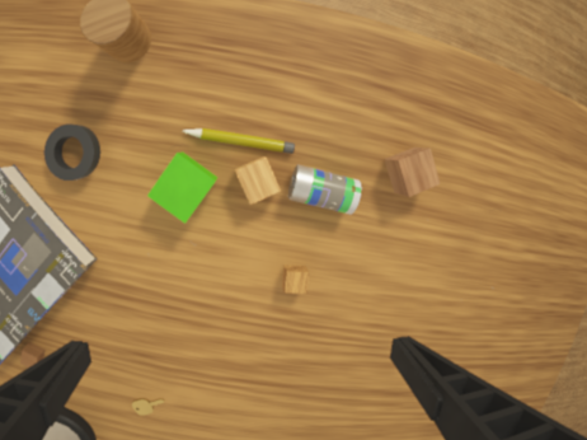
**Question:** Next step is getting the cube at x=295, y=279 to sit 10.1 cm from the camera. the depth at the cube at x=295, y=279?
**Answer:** Somewhere near 36.3 cm.

